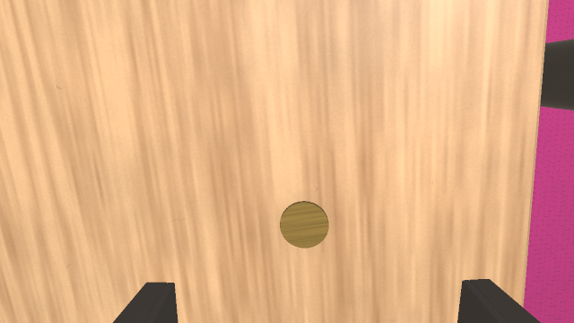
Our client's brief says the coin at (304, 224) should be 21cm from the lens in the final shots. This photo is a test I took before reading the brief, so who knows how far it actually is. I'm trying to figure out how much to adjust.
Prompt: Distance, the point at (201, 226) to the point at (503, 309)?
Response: Around 11.7cm, point to point.

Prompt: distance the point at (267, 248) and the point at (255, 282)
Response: About 1.8cm.

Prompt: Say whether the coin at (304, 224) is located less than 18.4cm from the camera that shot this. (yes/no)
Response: Yes

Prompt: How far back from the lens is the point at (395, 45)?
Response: The depth is 13.8cm.

